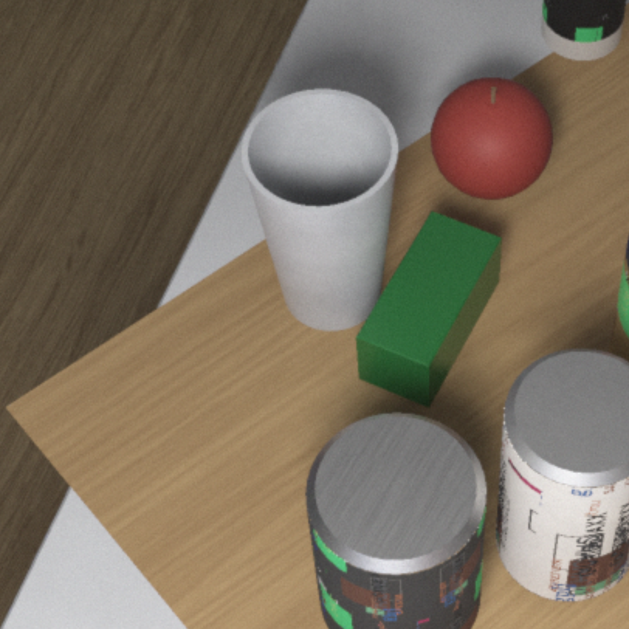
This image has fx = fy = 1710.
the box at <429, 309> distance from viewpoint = 0.825 m
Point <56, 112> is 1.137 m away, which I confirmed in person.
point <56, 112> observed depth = 1.137 m
